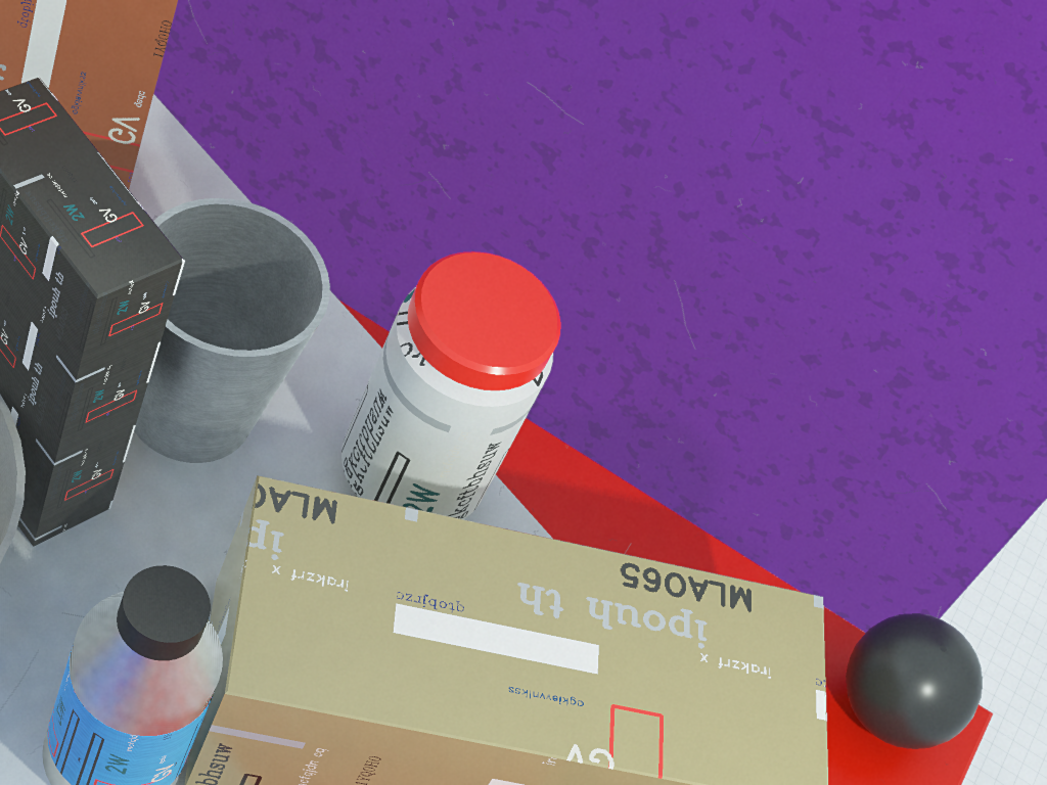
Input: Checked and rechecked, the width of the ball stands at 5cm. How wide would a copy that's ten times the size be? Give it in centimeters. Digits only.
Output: 50
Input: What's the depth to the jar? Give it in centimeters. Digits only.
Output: 82
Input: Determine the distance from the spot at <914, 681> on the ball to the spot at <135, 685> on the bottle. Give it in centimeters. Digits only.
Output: 30
